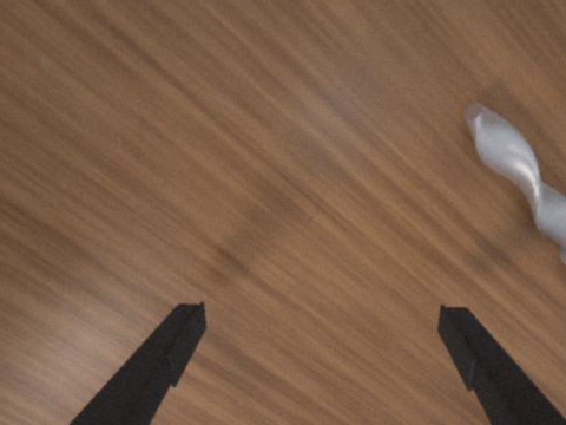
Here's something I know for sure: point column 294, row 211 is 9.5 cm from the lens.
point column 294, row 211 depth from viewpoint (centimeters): 9.5
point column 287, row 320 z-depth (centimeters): 10.6
